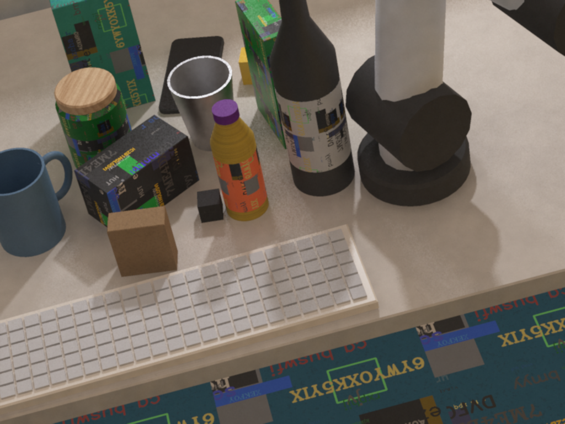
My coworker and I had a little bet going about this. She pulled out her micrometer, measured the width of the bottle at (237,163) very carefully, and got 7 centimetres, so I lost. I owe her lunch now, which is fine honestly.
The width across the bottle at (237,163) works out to 7 centimetres.
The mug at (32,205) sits 243 centimetres from the camera.
